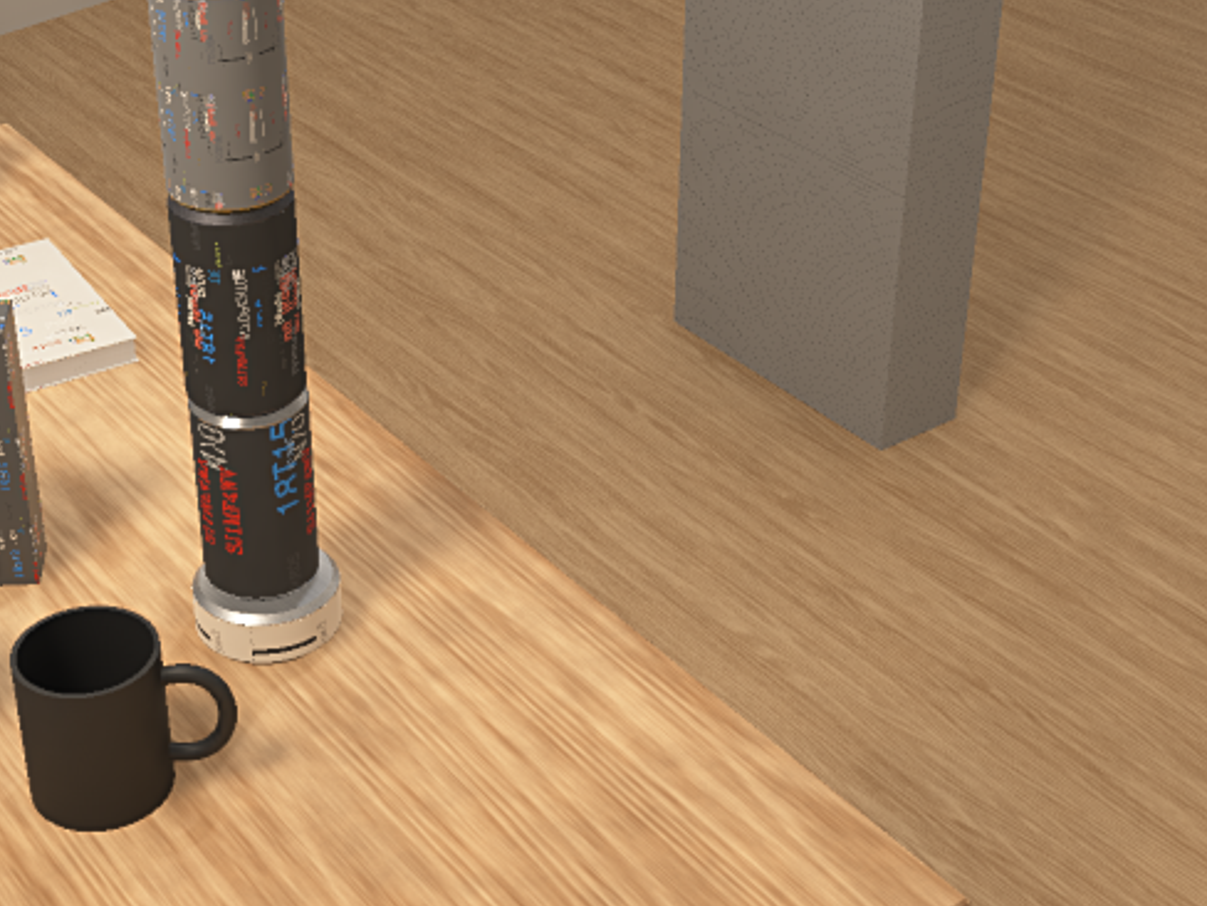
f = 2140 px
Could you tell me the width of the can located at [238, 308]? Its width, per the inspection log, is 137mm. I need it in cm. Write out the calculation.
Actual size = 13.7 cm (given)
No estimate is needed, so the answer is 13.7 cm.
